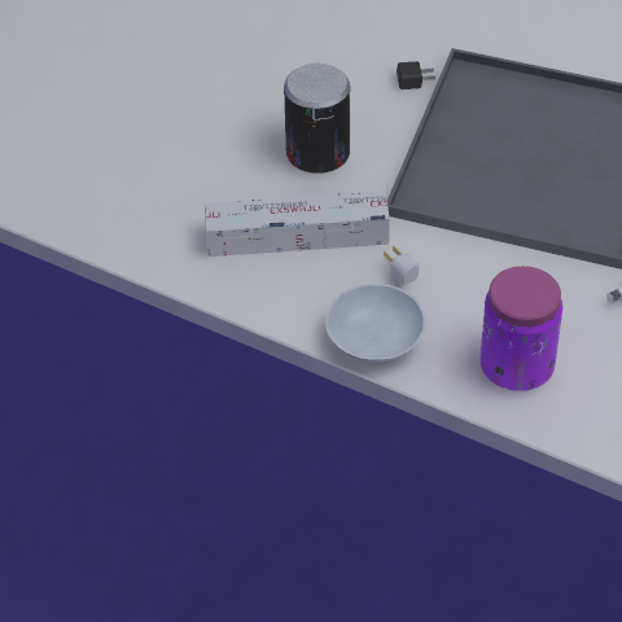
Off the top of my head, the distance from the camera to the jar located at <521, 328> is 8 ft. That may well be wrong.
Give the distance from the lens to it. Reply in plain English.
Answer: The distance between the lens and the jar located at <521, 328> is 6.1 ft.
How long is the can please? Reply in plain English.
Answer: The overall length of the can works out to 0.4 ft.
